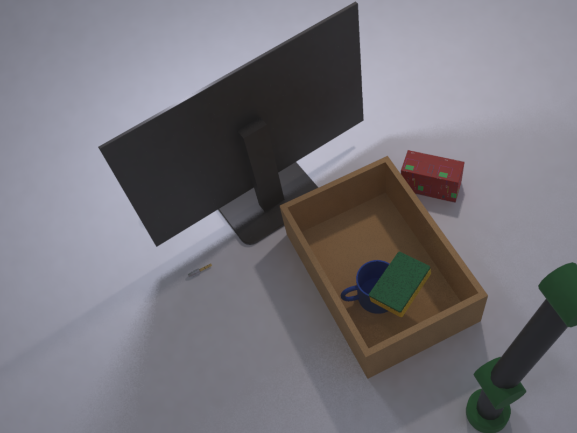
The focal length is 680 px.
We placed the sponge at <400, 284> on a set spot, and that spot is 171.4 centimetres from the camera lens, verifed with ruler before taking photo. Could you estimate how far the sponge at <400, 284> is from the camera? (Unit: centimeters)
171.4
